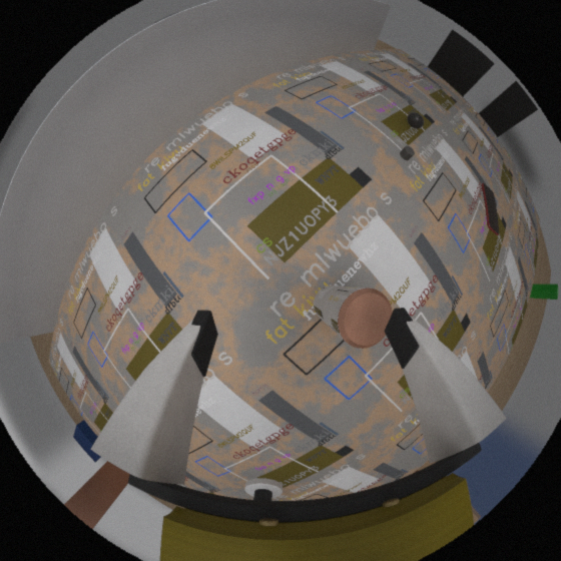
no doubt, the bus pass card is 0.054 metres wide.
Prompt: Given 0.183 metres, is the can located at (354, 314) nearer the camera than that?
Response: Yes.

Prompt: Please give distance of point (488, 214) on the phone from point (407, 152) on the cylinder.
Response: 0.306 metres.

